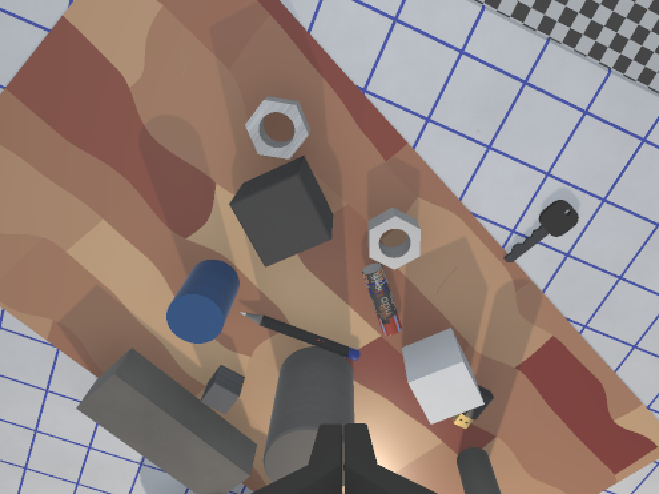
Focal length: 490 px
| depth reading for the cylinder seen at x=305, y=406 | 30.7 cm |
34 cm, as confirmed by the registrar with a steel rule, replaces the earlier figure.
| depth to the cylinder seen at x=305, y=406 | 34 cm |
